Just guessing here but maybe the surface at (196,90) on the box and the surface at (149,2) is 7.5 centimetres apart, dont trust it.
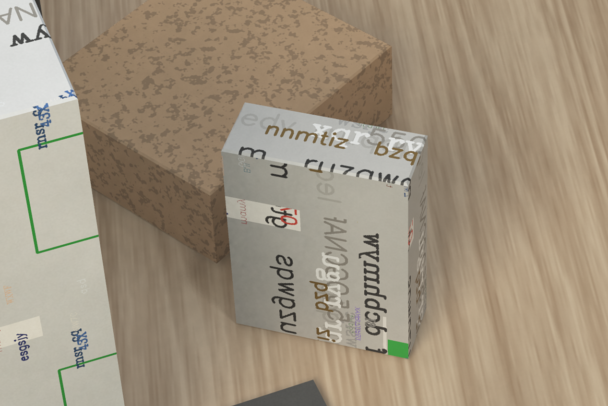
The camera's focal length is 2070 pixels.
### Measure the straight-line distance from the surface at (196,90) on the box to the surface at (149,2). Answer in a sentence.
Taking depth into account, the surface at (196,90) on the box and the surface at (149,2) are 6.1 centimetres apart.

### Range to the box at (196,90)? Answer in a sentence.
In camera coordinates, the box at (196,90) has a depth of 83.3 centimetres.

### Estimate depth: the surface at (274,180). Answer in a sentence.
The depth of the surface at (274,180) is 73.3 centimetres.

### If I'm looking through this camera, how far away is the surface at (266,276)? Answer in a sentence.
The depth of the surface at (266,276) is 77 centimetres.

